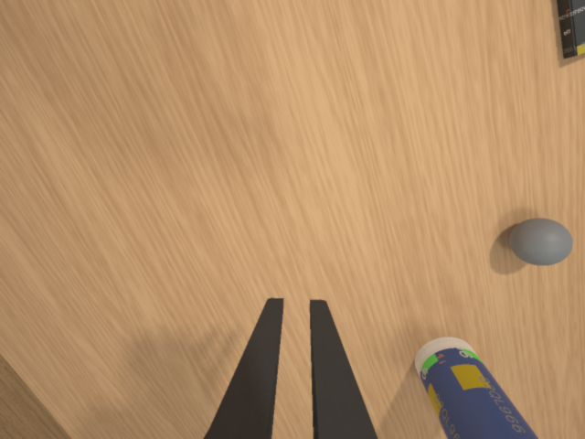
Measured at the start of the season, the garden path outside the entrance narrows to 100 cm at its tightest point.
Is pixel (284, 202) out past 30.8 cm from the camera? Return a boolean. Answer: false
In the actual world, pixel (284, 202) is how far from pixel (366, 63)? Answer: 12.9 cm
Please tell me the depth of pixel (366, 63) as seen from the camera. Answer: 21.5 cm
